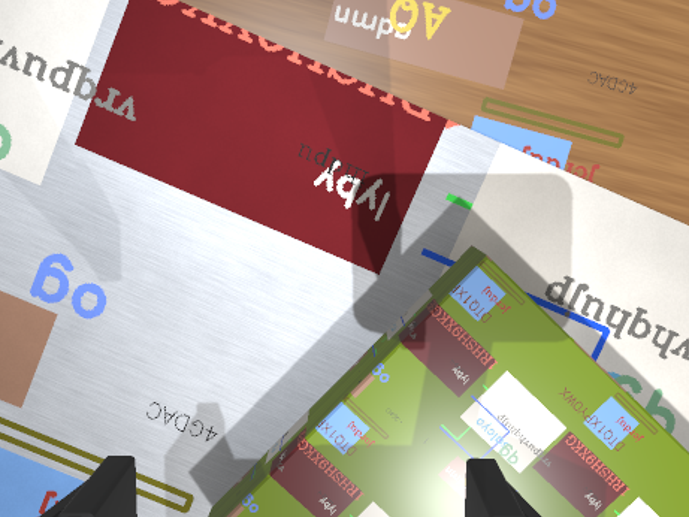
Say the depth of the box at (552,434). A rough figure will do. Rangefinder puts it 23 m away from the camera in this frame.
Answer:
23 m can't be right. It looks like about 23 centimetres.
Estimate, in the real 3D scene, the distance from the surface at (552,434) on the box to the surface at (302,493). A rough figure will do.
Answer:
Approx. 8 centimetres
